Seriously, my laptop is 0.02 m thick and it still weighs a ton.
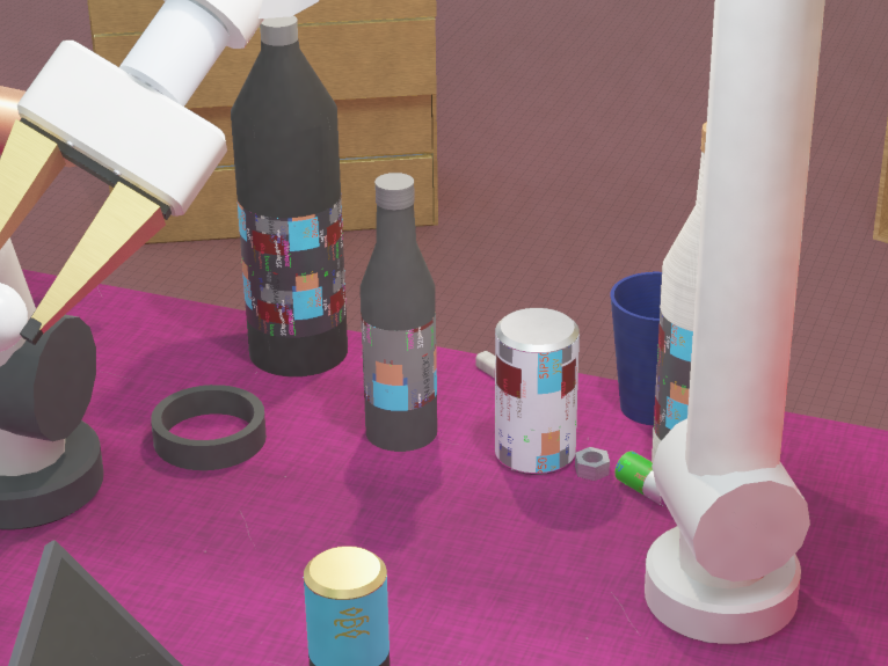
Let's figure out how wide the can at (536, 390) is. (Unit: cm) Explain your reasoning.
Distance ≈ 150.7 cm
Edges: (495, 391), (576, 391)
Size in pixels = 576 − 495 = 81 px
Focal length ≈ 1910 px
True size = distance × size in pixels / focal length = 150.7 × 81 / 1910 = 6.4 cm
